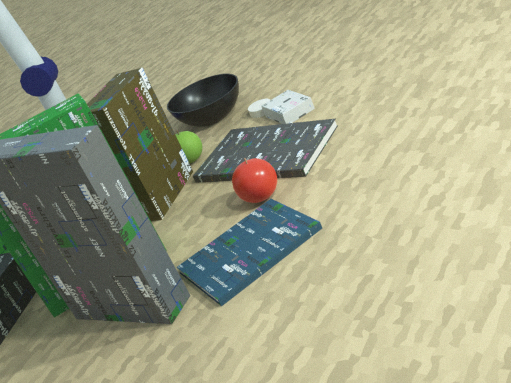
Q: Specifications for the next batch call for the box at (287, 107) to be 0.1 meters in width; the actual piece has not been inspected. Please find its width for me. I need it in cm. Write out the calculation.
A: Depth ≈ 134.5 cm
Edge pixels: (270, 118), (306, 96)
Size in pixels = √((306 - 270)² + (118 - 96)²) = 42 px
Focal length ≈ 690 px
Physical size = depth × size in pixels / focal length = 134.5 × 42 / 690 = 8.2 cm
